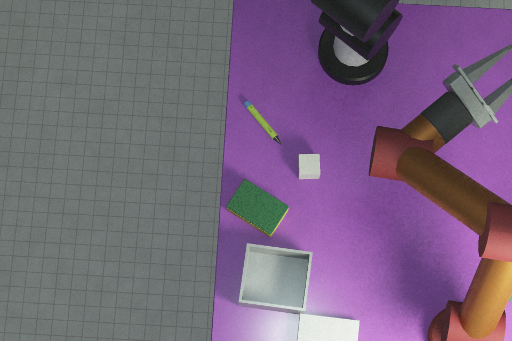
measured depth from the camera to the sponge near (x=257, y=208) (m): 2.14
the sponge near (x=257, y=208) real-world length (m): 0.1
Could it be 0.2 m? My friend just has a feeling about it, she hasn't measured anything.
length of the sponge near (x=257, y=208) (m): 0.1
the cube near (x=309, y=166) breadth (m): 0.04
